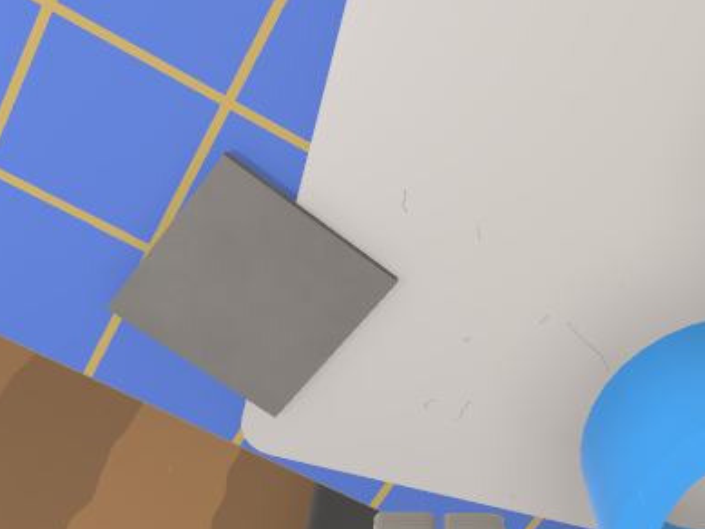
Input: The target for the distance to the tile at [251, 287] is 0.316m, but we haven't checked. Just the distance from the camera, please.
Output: Around 0.26m
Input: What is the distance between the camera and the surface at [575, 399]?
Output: Around 0.273m
